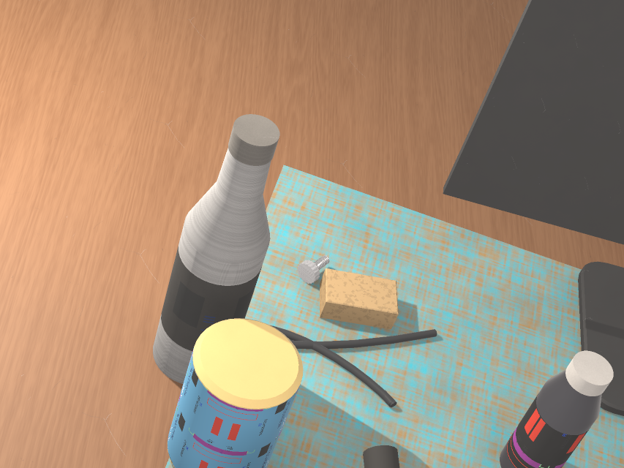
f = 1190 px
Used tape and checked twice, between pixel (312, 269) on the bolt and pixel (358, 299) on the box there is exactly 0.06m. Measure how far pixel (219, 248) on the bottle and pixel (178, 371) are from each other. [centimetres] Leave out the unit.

17

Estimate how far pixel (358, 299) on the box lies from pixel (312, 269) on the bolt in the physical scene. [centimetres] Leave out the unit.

6

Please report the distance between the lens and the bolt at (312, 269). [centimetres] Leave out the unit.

124.8

